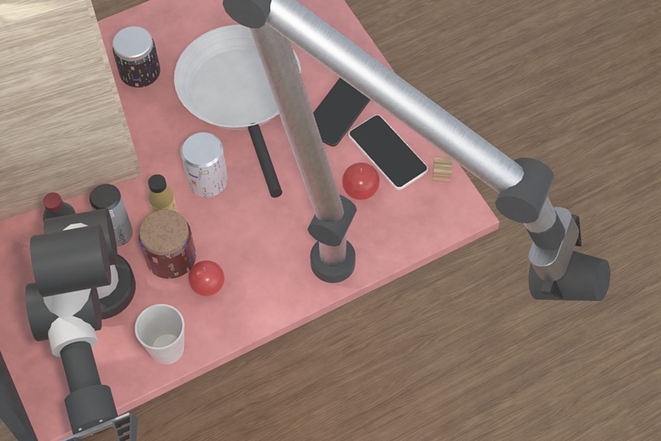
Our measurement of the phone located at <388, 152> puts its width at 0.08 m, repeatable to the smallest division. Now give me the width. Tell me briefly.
0.08 m
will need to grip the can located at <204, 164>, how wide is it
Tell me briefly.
0.08 m wide.
